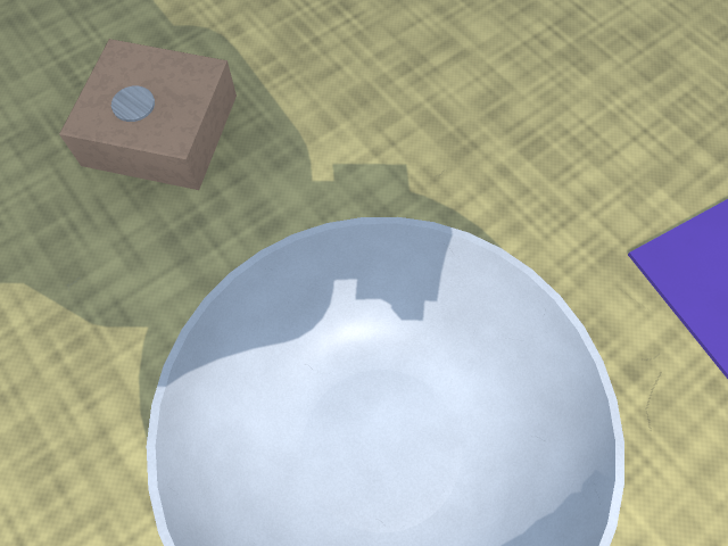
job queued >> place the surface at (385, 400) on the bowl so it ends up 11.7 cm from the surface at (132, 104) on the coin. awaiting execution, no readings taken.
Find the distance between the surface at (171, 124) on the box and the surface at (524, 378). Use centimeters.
Around 19.4 cm, point to point.

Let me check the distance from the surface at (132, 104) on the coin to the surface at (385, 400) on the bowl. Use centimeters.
Roughly 18 cm.

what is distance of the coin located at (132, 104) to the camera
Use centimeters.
Estimated at 30.6 cm.

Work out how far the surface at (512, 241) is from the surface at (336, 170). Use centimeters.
That's roughly 9.3 cm.

